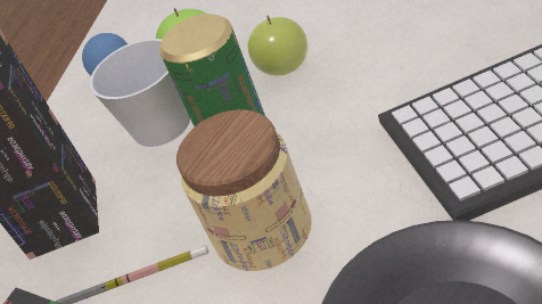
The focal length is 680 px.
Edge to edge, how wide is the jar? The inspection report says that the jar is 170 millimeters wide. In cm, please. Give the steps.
Real span = 17.0 cm (your figure)
Answer: 17.0 cm
